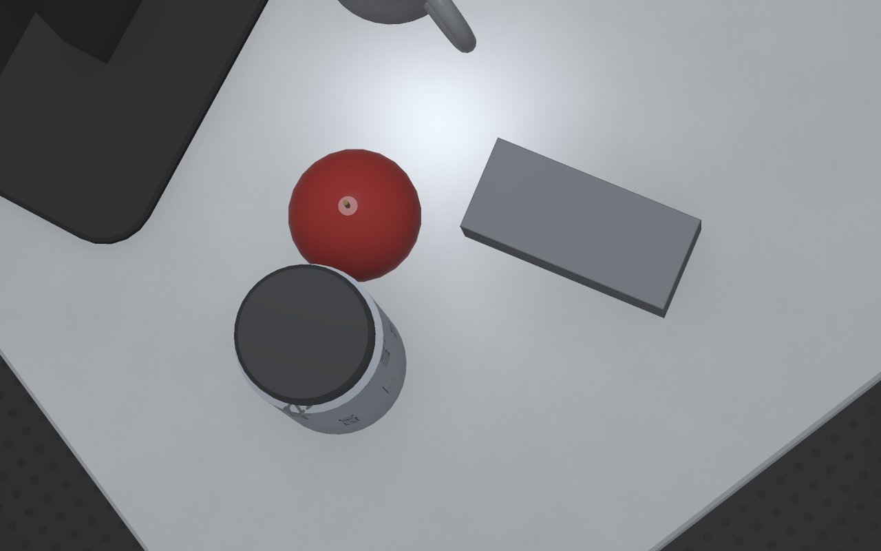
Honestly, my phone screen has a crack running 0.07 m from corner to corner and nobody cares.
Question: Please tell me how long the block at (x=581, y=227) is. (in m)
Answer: 0.11

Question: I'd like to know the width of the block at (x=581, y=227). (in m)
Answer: 0.05

